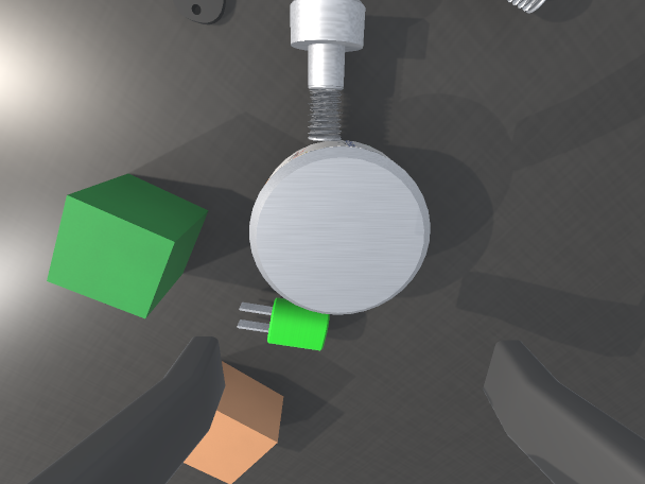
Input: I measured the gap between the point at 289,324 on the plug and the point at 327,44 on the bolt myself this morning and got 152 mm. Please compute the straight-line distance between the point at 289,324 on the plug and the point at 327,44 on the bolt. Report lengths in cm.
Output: 15.2
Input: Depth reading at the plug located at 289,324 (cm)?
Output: 20.2
